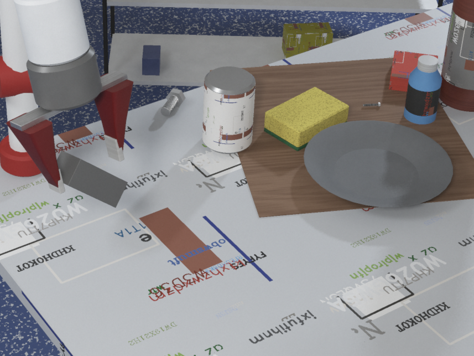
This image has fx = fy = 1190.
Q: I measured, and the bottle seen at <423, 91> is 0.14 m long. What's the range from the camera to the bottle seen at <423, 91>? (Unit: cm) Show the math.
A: Real size: about 14.0 cm, as given
Opposite edges: (418, 123), (429, 55)
Size in pixels = sqrt((429 - 418)^2 + (123 - 55)^2) = 69 px
Distance = focal length * real size / size in pixels = 1190 * 14.0 / 69 = 241.4 cm
